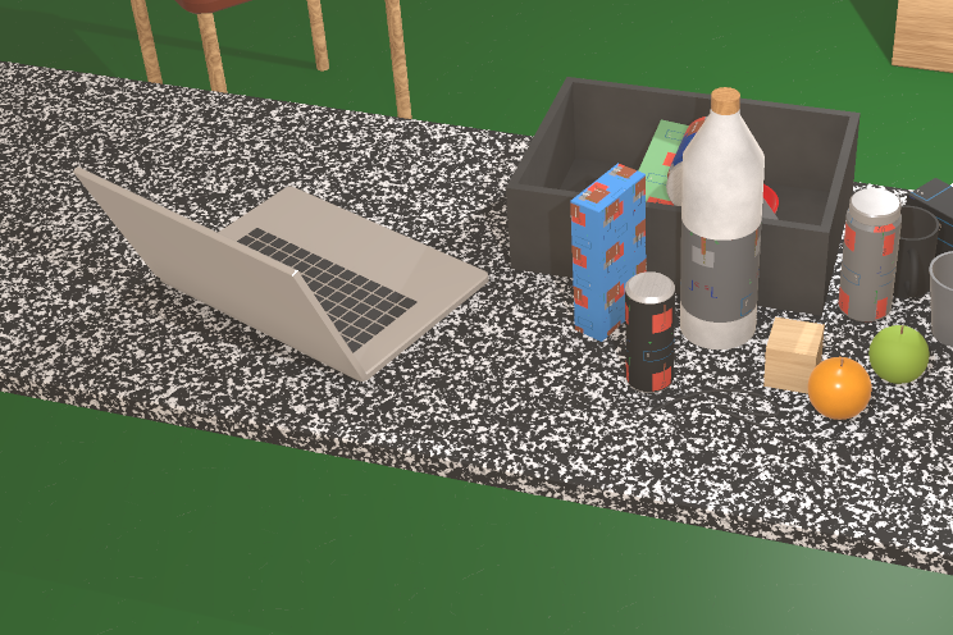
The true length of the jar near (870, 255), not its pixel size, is 0.16 metres.
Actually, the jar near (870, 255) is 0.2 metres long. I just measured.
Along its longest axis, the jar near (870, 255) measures 0.2 metres.
